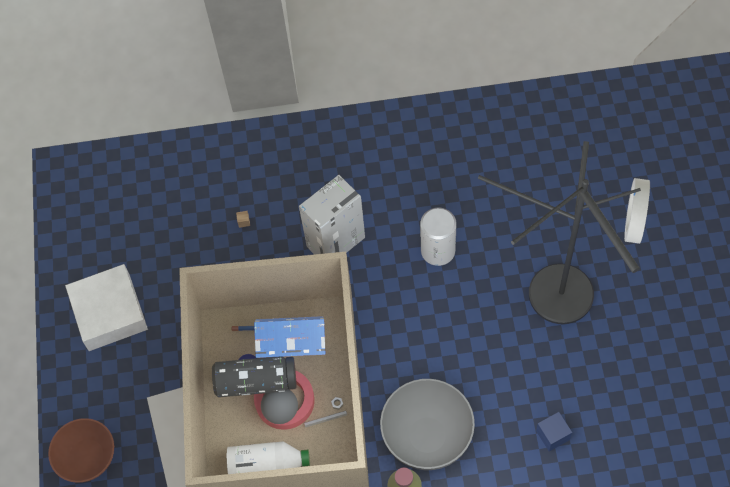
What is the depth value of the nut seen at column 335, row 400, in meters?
In camera coordinates, the nut seen at column 335, row 400 has a depth of 2.38m.
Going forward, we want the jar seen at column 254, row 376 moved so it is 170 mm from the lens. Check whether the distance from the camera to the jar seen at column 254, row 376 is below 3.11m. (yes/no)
Yes.
